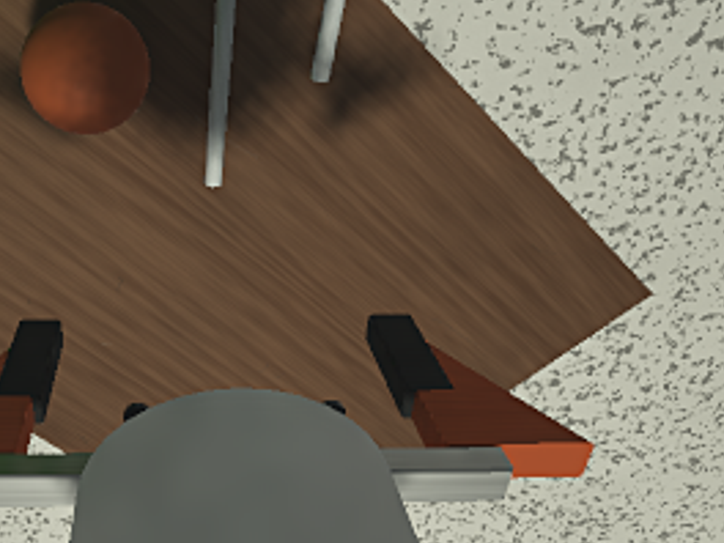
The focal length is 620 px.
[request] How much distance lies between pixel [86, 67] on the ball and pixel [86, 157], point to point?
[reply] 2.3 inches
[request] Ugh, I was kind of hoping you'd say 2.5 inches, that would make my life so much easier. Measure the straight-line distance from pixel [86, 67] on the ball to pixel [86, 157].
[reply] 2.3 inches
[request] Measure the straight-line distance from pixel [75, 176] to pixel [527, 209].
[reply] 6.8 inches
